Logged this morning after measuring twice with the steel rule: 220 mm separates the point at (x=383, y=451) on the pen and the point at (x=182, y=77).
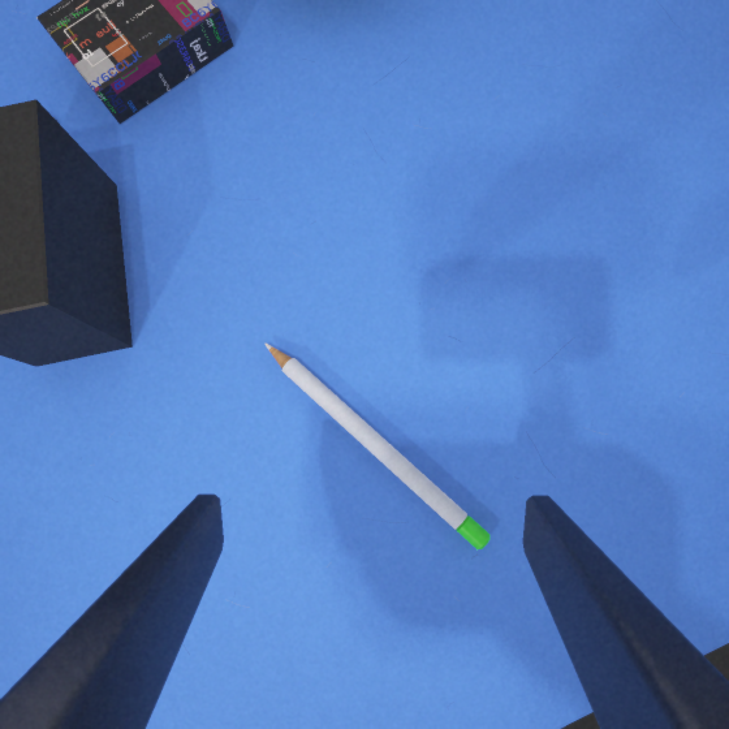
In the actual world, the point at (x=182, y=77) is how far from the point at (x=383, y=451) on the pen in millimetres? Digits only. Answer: 220
